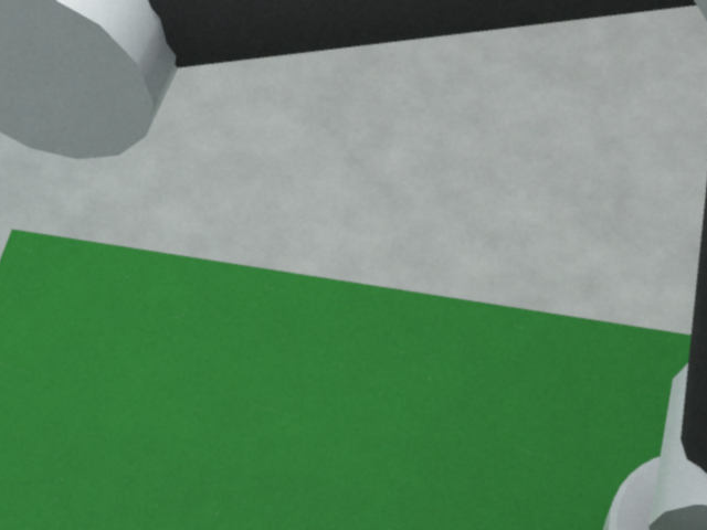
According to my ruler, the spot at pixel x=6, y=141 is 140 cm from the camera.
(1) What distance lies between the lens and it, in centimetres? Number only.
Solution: 140
